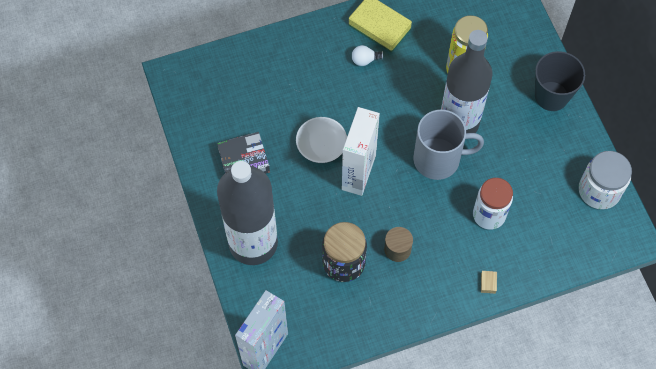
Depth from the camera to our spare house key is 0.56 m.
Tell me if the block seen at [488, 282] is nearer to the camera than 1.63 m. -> no
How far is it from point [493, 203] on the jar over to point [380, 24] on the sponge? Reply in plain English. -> The distance is about 0.45 m.
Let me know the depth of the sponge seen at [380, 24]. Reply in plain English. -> 2.21 m from the camera.
